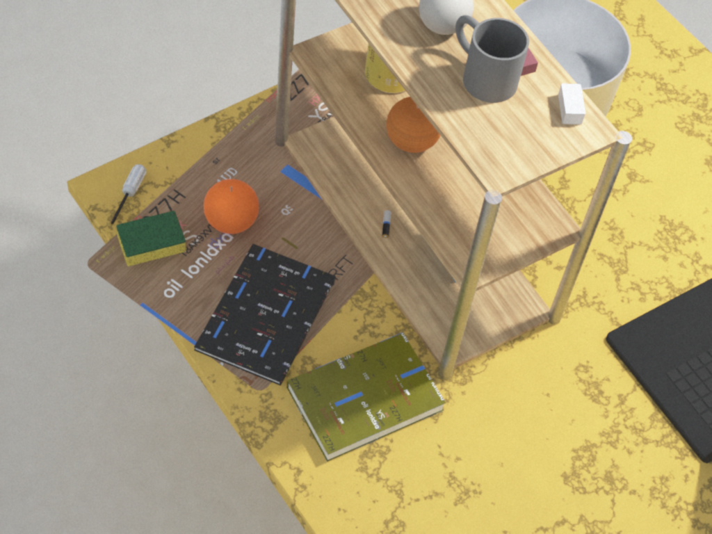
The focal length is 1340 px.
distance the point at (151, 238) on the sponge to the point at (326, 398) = 0.4m
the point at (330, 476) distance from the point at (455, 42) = 0.6m
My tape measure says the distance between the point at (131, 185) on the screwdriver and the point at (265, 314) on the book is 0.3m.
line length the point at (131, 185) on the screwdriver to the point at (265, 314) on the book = 0.3m
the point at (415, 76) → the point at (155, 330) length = 1.2m
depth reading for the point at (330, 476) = 1.8m
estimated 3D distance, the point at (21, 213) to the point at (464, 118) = 1.4m
